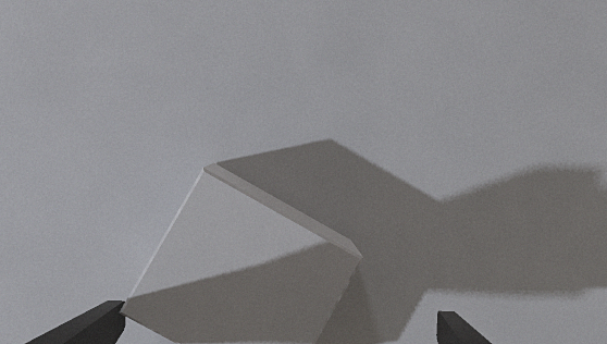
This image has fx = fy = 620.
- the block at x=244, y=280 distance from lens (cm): 15.6
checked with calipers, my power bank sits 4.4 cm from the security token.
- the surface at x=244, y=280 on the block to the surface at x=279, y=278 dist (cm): 0.9
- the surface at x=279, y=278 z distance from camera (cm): 15.6
